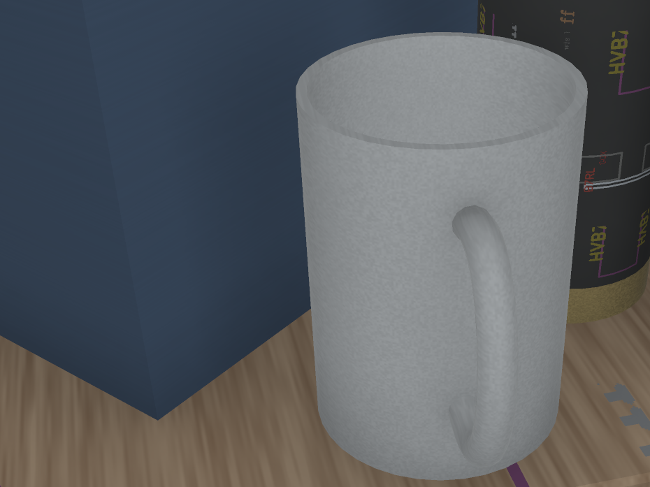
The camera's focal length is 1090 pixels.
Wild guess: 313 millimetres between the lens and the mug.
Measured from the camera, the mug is 285 millimetres away.
